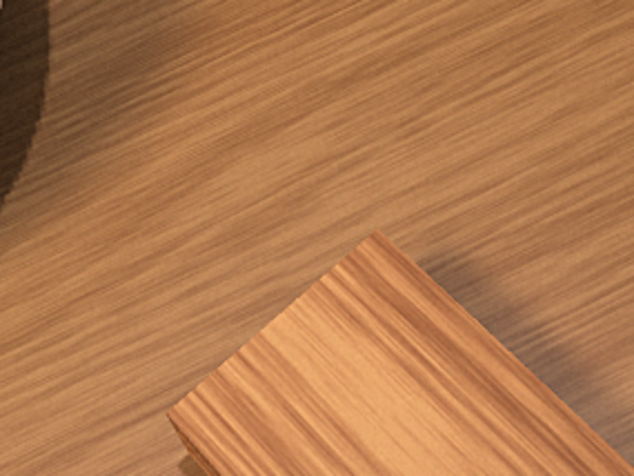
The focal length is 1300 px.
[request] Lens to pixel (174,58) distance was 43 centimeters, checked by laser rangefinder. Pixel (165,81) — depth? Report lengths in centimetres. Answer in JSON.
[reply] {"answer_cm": 42.7}
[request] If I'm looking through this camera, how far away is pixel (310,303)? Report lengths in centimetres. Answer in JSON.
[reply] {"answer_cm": 34.7}
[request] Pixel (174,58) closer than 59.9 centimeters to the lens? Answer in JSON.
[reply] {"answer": true}
